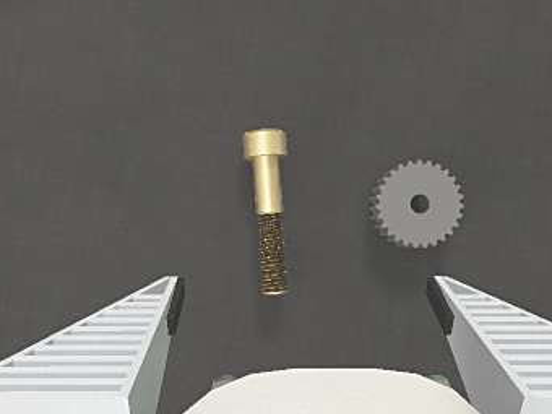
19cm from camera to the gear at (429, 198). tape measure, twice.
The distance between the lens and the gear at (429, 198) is 19cm.
